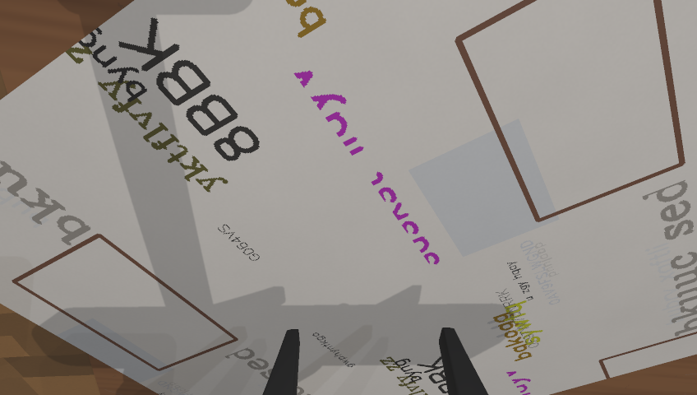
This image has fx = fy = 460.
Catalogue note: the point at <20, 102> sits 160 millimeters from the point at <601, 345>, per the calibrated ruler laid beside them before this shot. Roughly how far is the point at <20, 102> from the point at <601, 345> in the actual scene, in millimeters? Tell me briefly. According to the information above, 160 millimeters.
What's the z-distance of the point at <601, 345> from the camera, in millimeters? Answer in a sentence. That's 141 millimeters.
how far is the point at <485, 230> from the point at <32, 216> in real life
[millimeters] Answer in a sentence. It comes to 102 millimeters.
